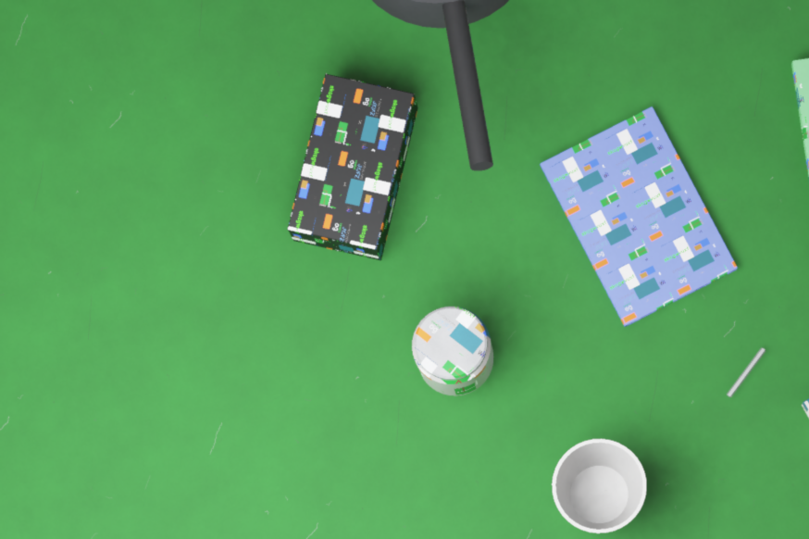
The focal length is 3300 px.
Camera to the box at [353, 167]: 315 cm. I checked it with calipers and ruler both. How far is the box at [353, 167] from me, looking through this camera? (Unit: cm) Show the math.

Depth: about 315.0 cm (your figure)
There's nothing to calculate: the depth is 315.0 cm.
